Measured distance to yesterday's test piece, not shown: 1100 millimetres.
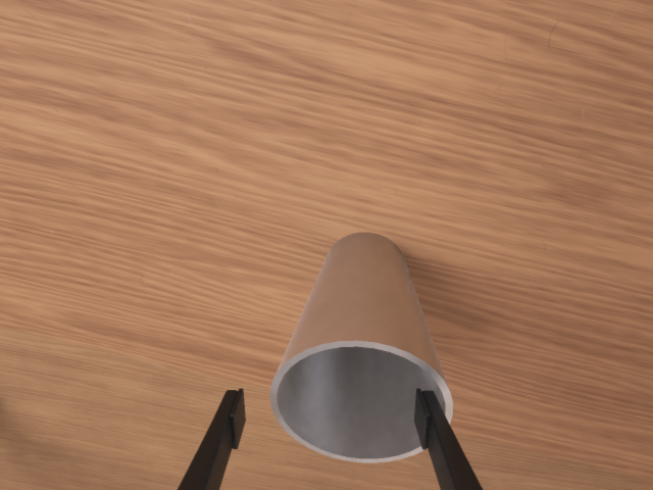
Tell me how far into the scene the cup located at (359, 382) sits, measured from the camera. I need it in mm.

206 millimetres

